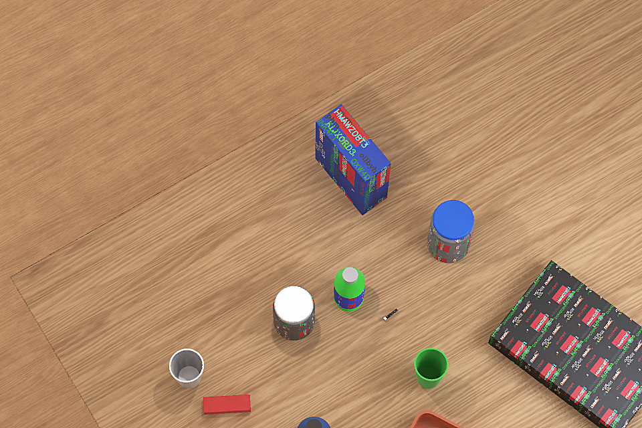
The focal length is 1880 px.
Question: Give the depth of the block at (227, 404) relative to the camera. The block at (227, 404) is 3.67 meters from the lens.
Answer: 3.67 meters

